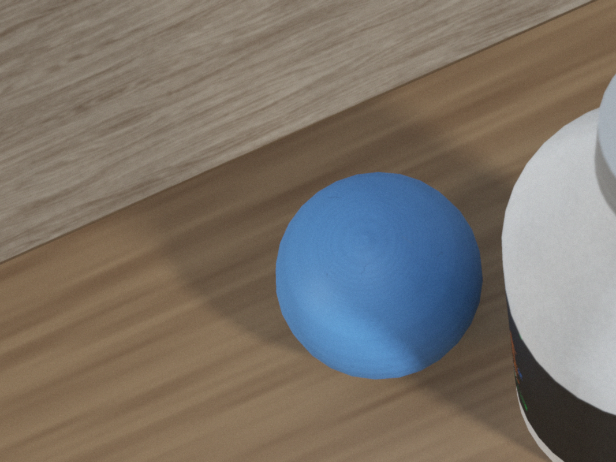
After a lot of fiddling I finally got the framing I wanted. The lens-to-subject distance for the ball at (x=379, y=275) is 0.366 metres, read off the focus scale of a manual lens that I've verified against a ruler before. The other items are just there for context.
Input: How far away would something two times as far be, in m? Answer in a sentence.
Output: It works out to 0.732 metres.
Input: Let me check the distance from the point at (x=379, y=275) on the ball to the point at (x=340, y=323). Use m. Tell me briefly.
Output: Straight line: 0.021 metres.
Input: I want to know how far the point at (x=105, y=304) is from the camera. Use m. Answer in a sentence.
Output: The depth is 0.46 metres.
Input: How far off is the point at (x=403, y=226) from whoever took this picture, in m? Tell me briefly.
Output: 0.371 metres from the camera.
